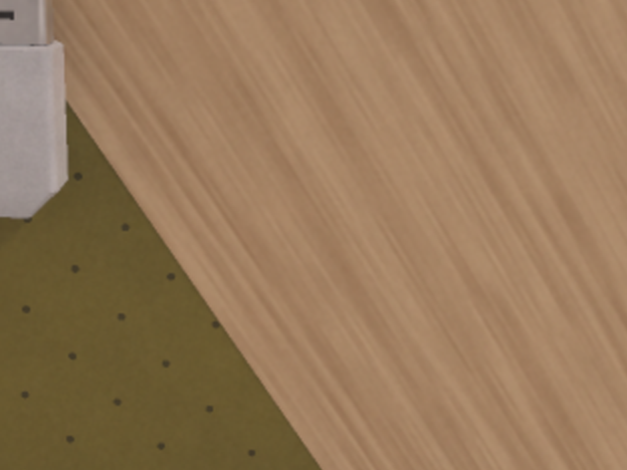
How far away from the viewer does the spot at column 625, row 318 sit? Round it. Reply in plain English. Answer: The spot at column 625, row 318 sits about 9 inches away.
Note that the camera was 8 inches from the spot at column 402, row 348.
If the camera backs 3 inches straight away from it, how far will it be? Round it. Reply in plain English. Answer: That comes to 11 inches.
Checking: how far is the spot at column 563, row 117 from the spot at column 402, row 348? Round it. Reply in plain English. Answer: It comes to 2 inches.
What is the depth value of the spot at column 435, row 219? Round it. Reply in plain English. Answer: The depth is 8 inches.
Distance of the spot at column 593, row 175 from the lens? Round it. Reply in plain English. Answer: It's 8 inches away.
